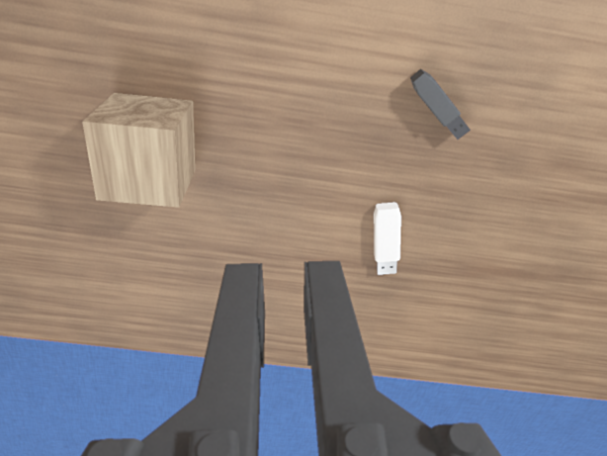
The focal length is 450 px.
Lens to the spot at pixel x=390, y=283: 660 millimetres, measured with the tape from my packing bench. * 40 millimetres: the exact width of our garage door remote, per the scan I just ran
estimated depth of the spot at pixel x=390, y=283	660 millimetres.
